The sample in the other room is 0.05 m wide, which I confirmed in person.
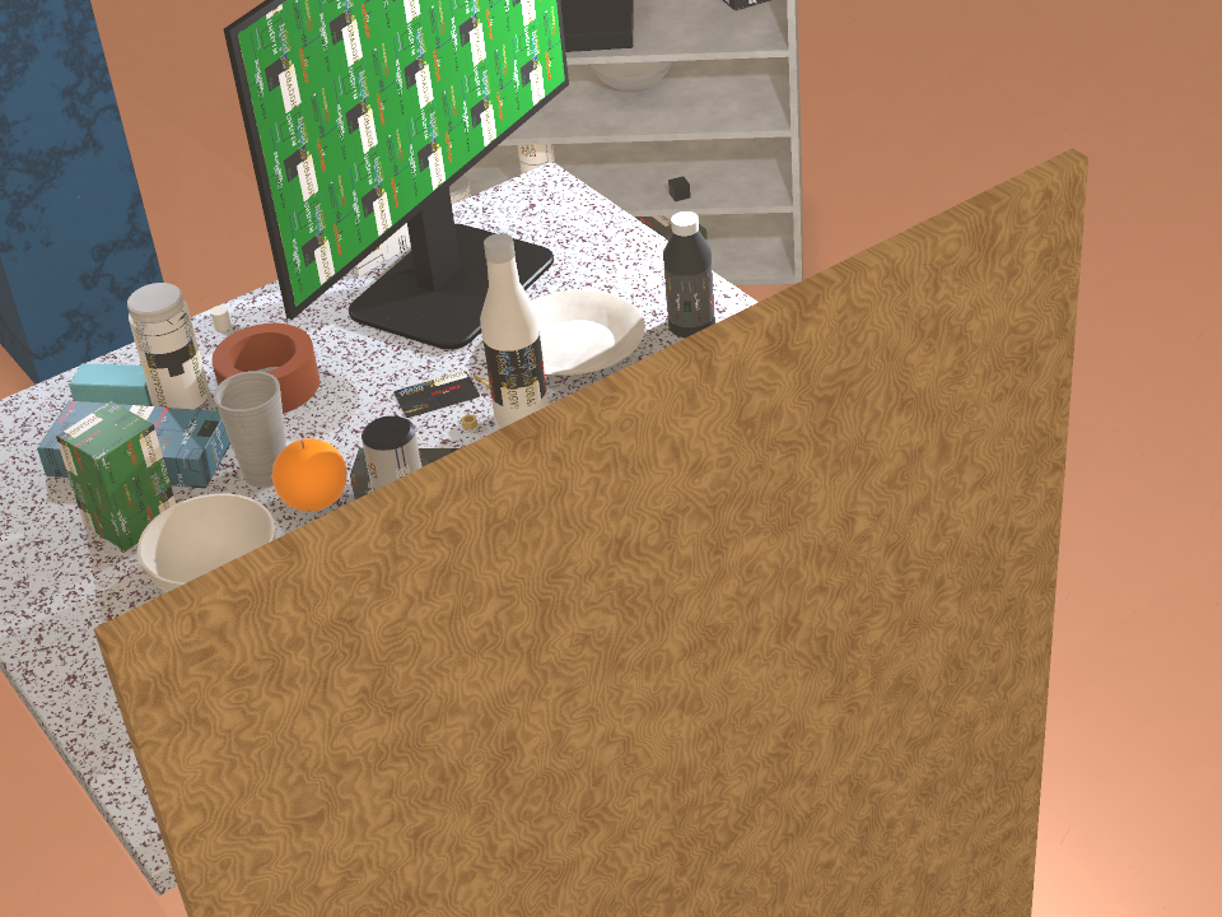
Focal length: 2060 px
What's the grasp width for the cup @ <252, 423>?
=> 0.06 m.
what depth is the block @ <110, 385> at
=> 2.3 m.
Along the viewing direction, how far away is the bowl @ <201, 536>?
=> 2.1 m.
